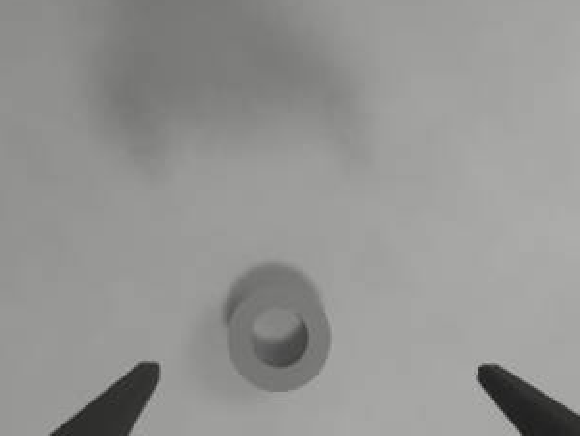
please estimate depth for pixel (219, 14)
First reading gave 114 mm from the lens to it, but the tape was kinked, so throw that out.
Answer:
311 mm
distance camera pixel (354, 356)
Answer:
277 mm
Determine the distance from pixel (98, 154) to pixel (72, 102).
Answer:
38 mm
